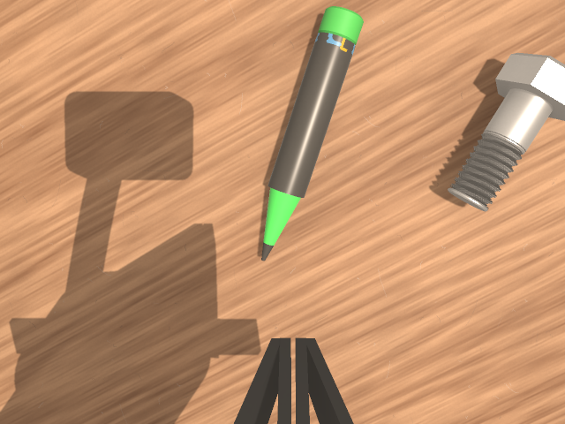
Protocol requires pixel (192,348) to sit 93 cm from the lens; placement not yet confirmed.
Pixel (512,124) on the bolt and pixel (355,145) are 7 cm apart.
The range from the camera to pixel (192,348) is 24 cm.
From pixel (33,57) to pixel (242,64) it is 10 cm.
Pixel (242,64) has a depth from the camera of 22 cm.
